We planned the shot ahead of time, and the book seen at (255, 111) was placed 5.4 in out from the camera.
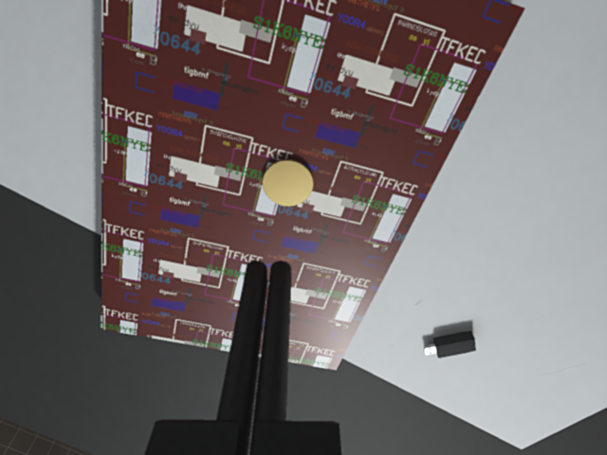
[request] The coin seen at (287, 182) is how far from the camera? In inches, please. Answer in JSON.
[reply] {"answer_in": 5.9}
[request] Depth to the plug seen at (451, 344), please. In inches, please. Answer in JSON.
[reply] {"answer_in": 8.3}
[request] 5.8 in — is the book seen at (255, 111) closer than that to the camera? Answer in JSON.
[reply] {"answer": true}
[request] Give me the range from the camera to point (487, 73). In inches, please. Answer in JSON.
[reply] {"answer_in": 5.2}
